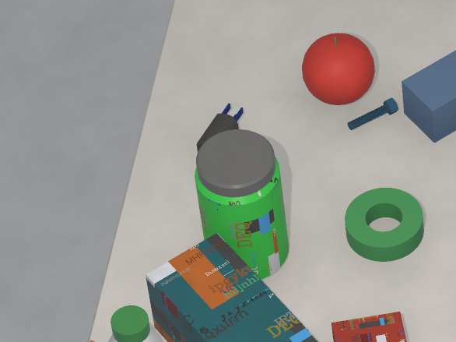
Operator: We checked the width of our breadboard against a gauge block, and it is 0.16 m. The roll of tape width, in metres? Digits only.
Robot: 0.07
